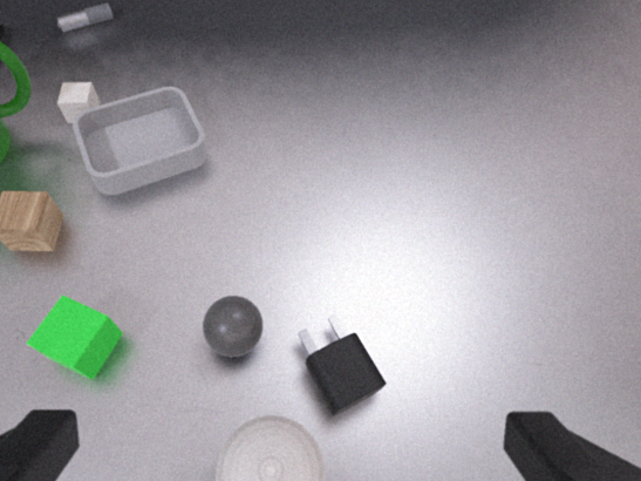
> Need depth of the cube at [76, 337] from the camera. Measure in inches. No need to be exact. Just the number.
10
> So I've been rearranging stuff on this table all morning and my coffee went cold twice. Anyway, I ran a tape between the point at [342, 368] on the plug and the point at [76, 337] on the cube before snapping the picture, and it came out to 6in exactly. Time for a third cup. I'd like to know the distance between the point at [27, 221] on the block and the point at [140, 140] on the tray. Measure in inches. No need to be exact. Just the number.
4
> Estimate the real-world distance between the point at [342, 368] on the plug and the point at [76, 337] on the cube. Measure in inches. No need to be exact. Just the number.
6
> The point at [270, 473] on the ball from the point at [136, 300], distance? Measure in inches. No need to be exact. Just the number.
6
